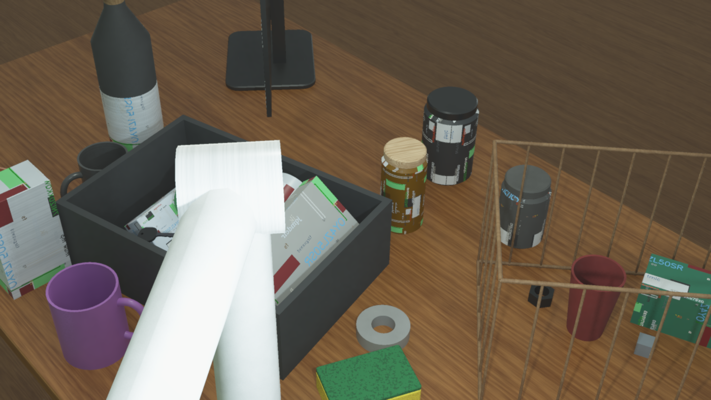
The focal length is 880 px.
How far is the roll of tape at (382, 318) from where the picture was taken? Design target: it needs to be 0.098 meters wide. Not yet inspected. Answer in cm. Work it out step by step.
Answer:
True size ≈ 7.1 cm
Edges: (356, 328), (410, 328)
Size in pixels = 410 − 356 = 54 px
Distance = focal length × true size / size in pixels = 880 × 7.1 / 54 = 115.7 cm
